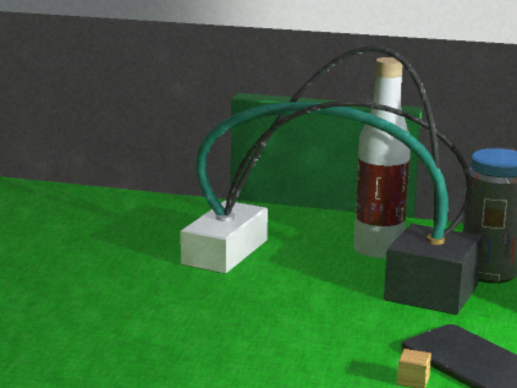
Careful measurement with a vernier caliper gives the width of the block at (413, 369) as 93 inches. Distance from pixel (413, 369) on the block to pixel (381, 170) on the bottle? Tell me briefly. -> 12.7 inches or so.
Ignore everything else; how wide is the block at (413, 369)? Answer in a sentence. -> About 1.1 inches, going by the photo. Is 93 inches a typo?
